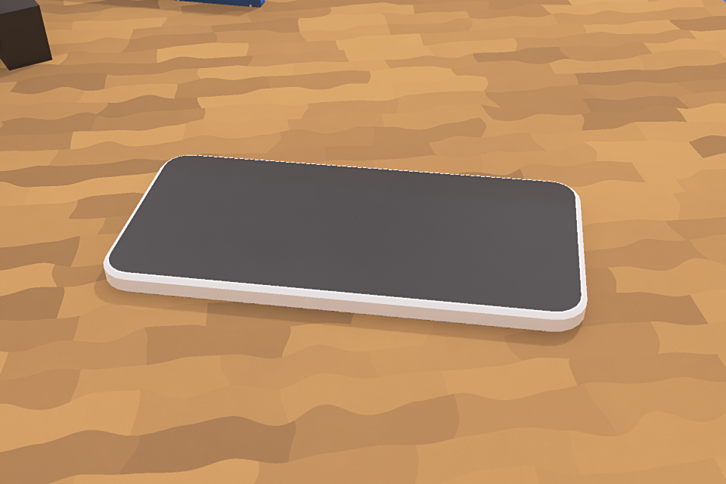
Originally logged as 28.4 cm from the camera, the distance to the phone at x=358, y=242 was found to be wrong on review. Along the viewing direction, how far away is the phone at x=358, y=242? 30.4 cm.
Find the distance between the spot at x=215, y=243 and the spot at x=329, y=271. 4.2 cm.
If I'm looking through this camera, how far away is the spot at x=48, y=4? 49.4 cm.
